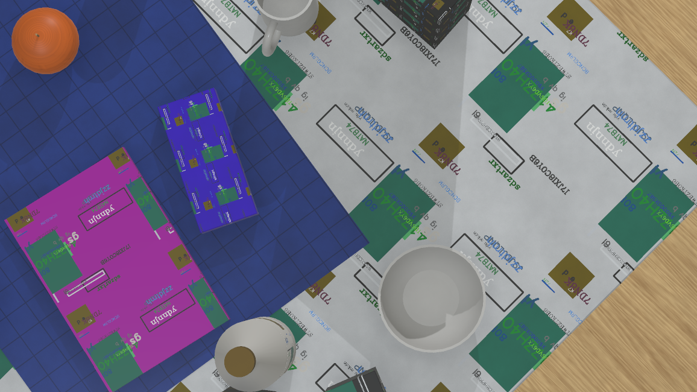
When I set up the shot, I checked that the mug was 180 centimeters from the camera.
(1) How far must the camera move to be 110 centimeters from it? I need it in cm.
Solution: 70 centimeters
